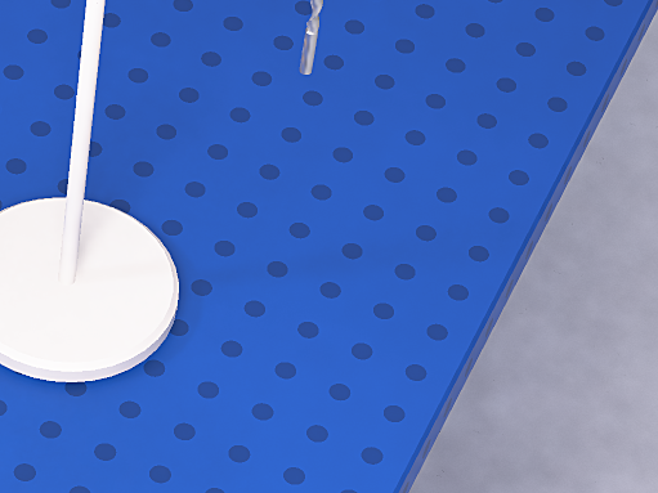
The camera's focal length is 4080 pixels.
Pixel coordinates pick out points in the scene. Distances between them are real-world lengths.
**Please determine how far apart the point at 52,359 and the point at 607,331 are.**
Measured in 3D, the distance from the point at 52,359 to the point at 607,331 is 94 cm.

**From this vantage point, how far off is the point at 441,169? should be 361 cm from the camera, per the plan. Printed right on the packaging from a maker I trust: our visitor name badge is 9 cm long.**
The point at 441,169 has a depth from the camera of 203 cm.

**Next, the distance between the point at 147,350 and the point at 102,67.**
A straight line from the point at 147,350 to the point at 102,67 would be 19 cm long.

